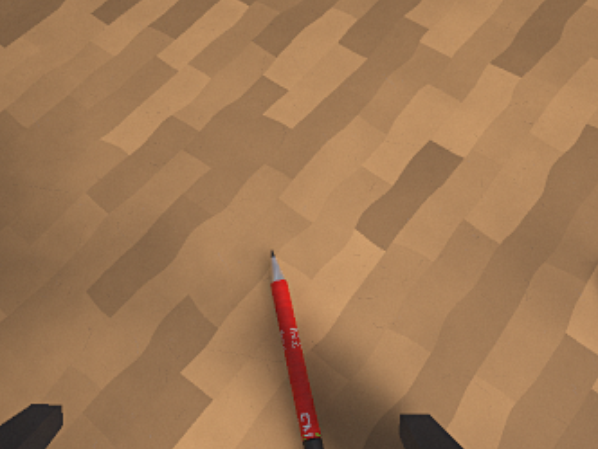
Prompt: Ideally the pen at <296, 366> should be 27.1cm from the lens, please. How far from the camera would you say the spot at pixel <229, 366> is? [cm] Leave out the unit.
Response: 25.7

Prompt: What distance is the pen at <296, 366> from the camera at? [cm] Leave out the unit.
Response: 24.8

